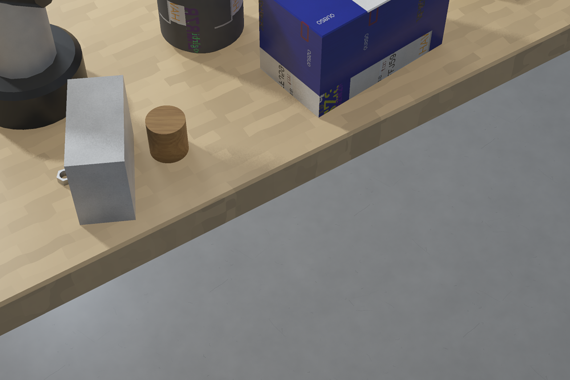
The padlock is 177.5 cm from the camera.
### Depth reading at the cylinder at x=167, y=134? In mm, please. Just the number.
587

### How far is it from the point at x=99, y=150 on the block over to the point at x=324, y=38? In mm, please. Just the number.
156

